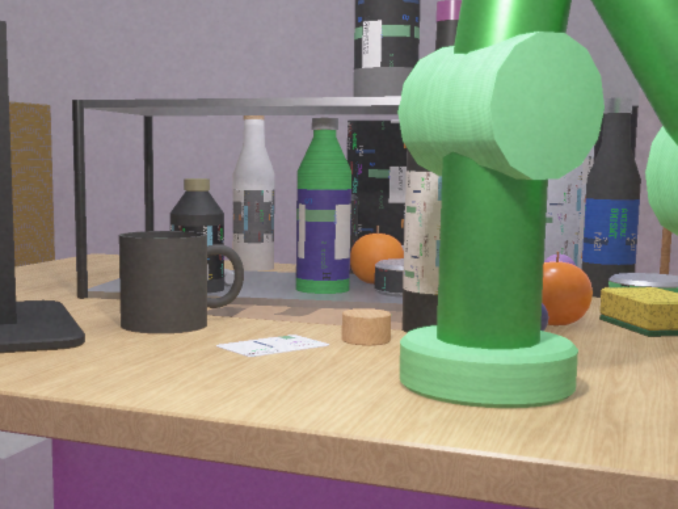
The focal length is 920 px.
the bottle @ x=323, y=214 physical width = 2.4 inches
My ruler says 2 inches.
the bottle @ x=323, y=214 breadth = 2 inches
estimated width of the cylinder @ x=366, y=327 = 1.4 inches
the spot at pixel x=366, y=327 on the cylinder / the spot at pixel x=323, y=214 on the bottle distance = 8.5 inches
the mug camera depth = 27.8 inches
